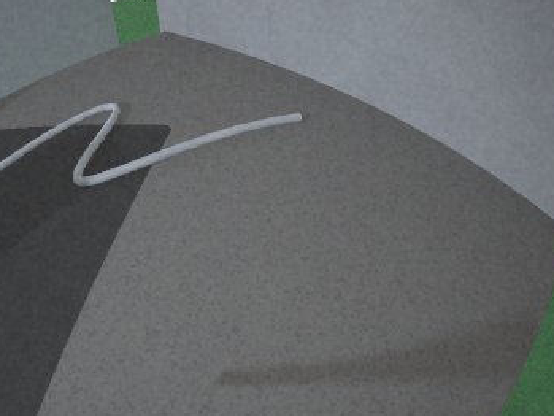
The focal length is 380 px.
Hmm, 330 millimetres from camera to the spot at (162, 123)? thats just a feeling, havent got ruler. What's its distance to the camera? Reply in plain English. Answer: It's roughly 287 millimetres from the lens.
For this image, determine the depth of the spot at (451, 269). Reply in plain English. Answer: Its depth is about 200 millimetres.
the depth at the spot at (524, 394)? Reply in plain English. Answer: The spot at (524, 394) sits about 893 millimetres away.
